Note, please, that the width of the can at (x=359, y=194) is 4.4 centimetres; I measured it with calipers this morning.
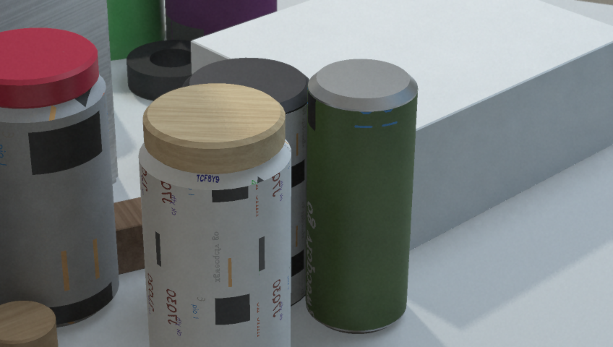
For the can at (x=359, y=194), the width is 4.4 centimetres.
